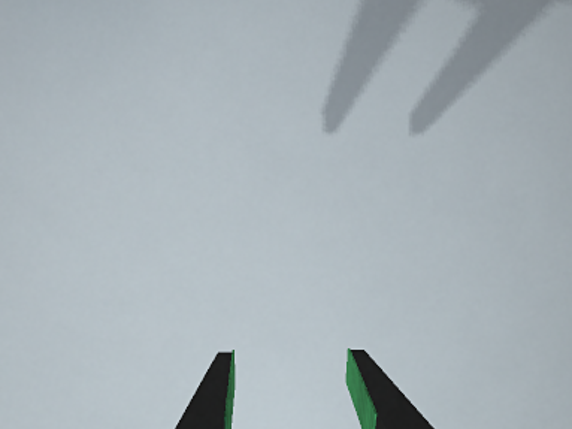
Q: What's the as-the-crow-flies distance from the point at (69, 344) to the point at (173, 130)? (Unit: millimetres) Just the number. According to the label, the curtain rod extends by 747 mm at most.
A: 167
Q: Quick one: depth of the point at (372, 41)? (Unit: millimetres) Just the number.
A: 231
